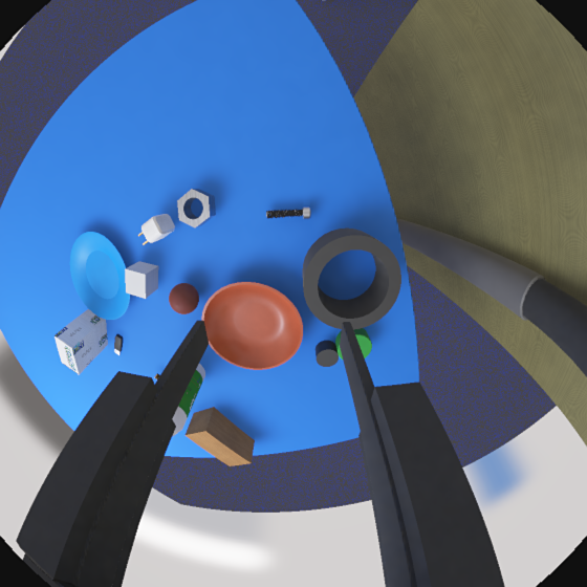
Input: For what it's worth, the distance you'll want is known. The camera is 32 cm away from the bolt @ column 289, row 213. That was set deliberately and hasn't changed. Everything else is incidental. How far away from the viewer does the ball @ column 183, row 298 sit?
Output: 34 cm.
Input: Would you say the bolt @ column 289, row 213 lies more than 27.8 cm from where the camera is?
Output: Yes.
